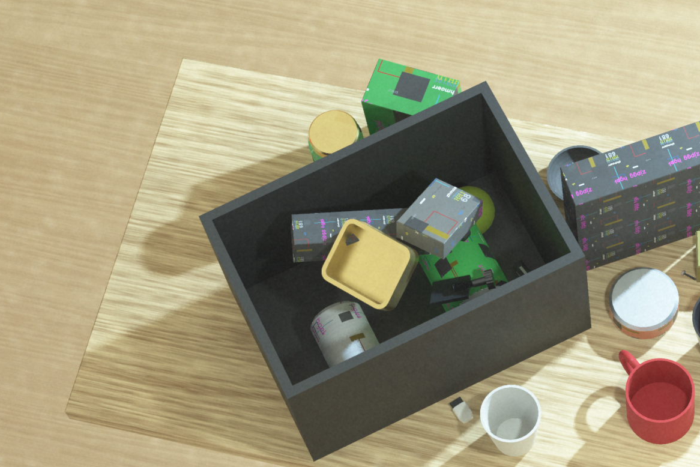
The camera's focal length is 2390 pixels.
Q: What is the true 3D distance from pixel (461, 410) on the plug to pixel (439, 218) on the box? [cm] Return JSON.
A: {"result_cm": 26}
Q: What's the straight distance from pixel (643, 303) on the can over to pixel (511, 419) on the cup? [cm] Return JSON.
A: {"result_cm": 21}
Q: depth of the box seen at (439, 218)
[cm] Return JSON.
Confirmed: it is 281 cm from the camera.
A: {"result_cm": 281}
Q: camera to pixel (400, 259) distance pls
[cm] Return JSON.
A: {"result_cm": 281}
